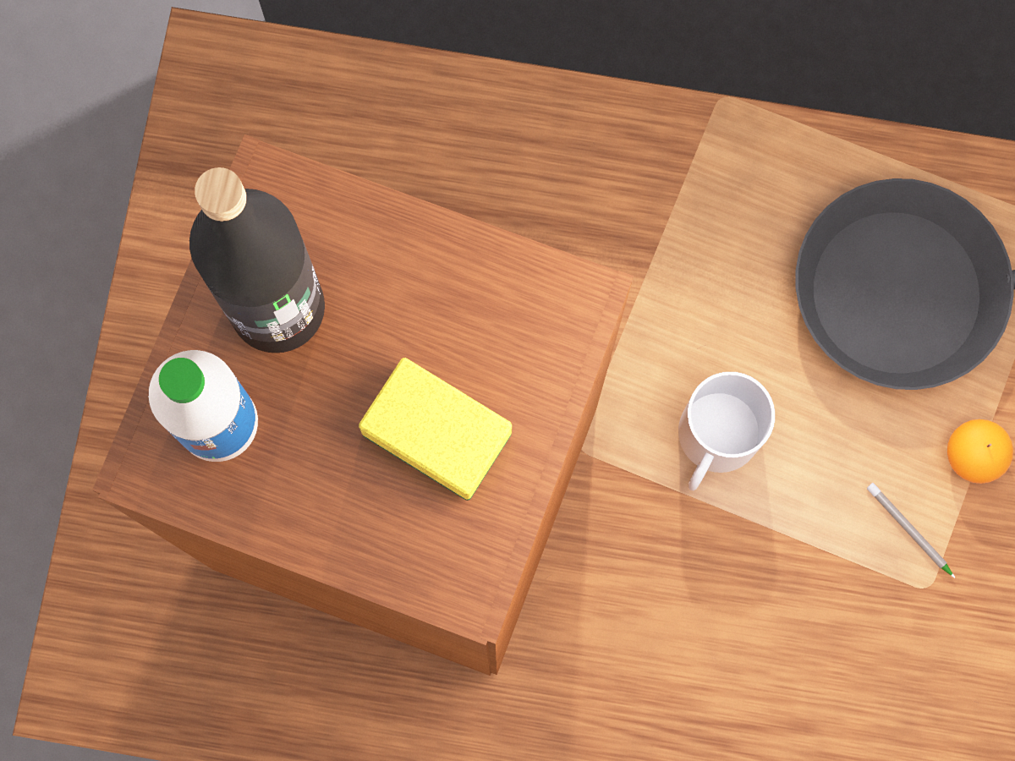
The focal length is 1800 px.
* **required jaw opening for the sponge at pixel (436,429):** 0.07 meters.
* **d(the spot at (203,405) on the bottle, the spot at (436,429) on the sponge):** 0.19 meters.
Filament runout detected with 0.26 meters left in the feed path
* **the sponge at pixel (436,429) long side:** 0.1 meters.
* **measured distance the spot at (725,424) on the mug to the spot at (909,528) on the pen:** 0.23 meters.
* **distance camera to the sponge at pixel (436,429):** 1.37 meters.
